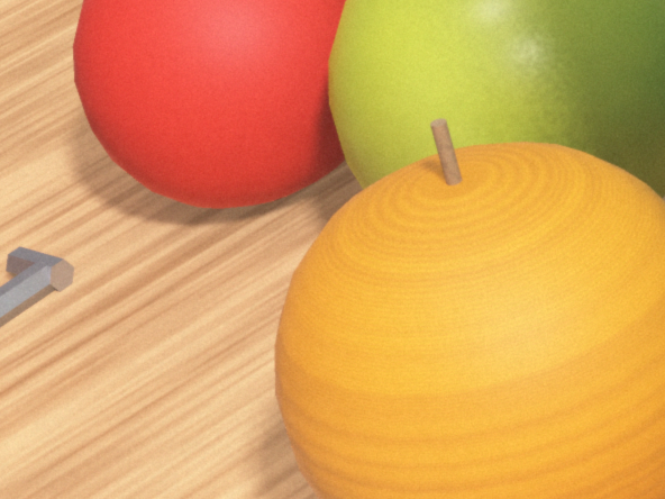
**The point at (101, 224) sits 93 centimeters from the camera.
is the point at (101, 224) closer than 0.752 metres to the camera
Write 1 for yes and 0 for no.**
0

